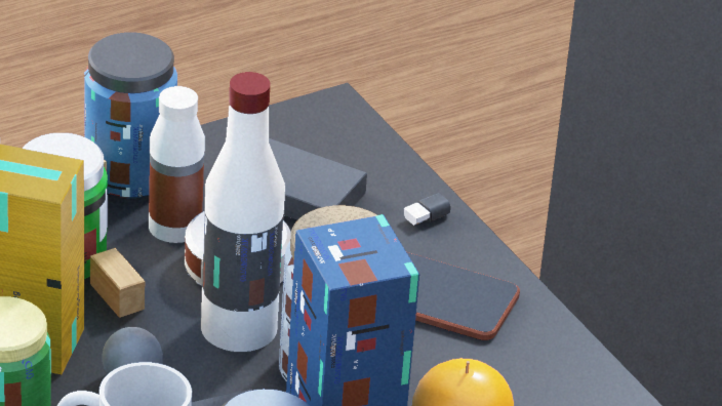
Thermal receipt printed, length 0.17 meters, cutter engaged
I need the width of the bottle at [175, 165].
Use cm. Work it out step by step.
Distance ~ 246.1 cm
Edges: (149, 164), (203, 165)
Size in pixels = sqrt((203 - 149)**2 + (165 - 164)**2) = 54 px
Focal length ~ 3090 px
Real size = distance * size in pixels / focal length = 246.1 * 54 / 3090 = 4.3 cm
